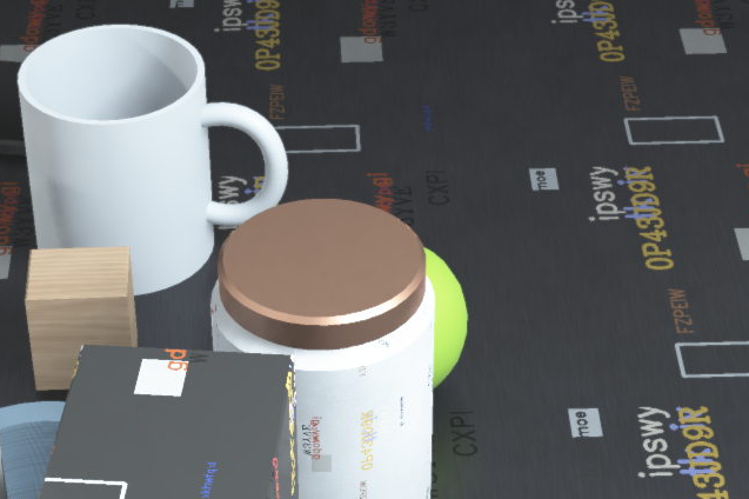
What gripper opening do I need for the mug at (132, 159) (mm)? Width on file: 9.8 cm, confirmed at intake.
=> 98 mm.
